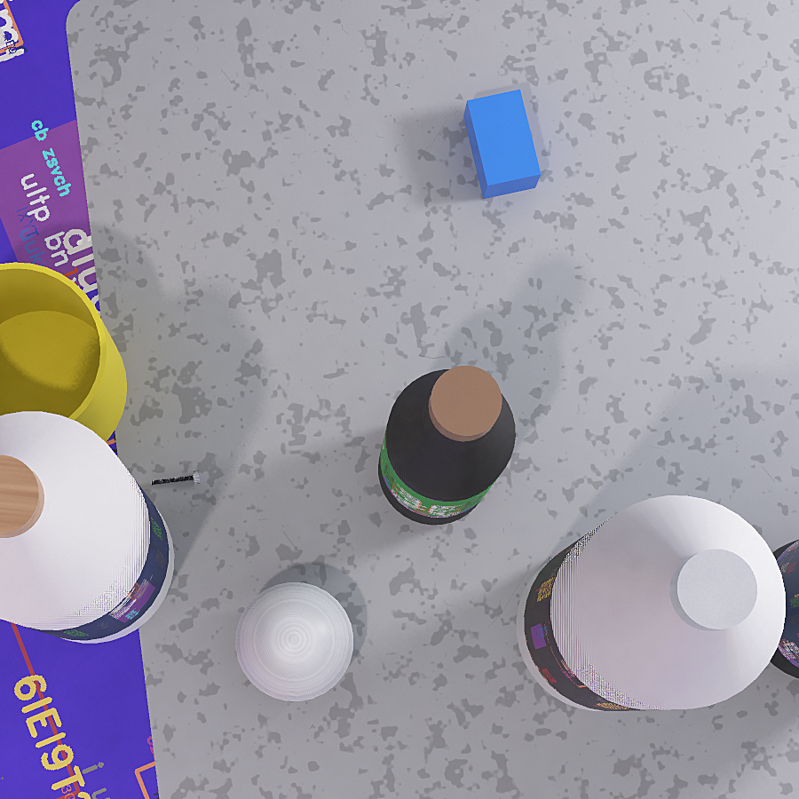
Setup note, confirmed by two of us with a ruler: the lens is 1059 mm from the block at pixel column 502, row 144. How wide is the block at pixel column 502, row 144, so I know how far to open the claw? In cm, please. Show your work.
Distance from the camera ≈ 105.9 cm (from the question)
Endpoints: (471, 151), (531, 137)
Span in the image = sqrt((531 - 471)^2 + (151 - 137)^2) = 62 px
Focal length ≈ 1970 px
Physical span = distance from the camera * span in the image / focal length = 105.9 * 62 / 1970 = 3.3 cm
